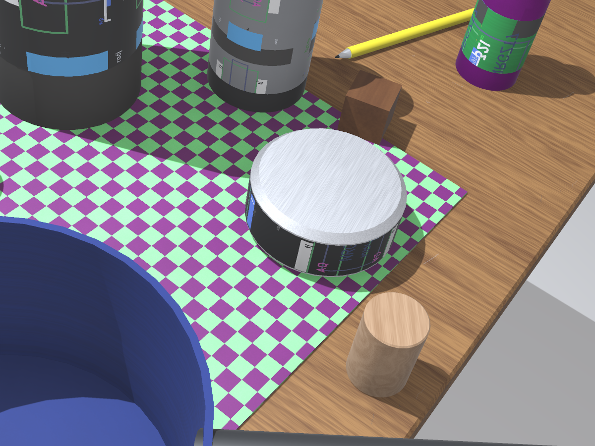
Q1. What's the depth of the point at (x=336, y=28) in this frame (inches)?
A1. 24.6 inches

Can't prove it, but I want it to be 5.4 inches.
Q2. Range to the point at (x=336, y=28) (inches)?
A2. 24.6 inches

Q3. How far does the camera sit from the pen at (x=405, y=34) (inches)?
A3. 24.4 inches

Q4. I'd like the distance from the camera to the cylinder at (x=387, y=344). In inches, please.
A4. 15.7 inches

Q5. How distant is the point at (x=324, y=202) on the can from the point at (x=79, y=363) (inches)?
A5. 5.8 inches

